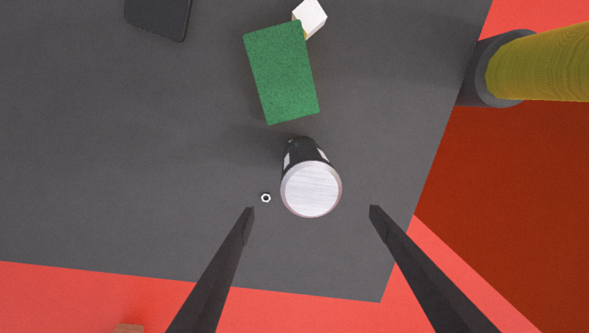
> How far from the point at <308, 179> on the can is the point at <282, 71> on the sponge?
It comes to 0.134m.
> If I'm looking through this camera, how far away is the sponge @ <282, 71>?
Roughly 0.241m.
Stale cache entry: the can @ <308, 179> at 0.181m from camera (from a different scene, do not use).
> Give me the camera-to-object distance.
0.179m, roughly.
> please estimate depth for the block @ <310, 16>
0.236m, roughly.
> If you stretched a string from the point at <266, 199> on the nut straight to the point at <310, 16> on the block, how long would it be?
0.238m or so.
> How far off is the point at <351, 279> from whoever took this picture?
Roughly 0.379m.
